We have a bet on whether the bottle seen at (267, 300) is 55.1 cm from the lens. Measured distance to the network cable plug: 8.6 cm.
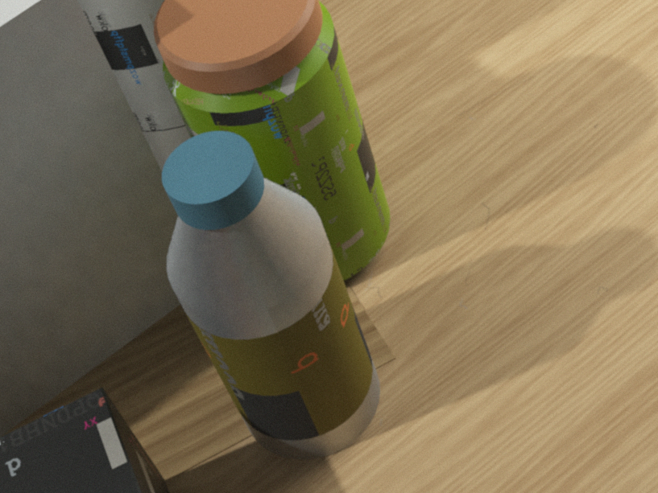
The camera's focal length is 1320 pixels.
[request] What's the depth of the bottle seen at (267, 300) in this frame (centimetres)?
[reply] Roughly 42.3 cm from the viewpoint.
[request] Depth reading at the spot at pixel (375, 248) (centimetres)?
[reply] Looks like 54.2 cm.
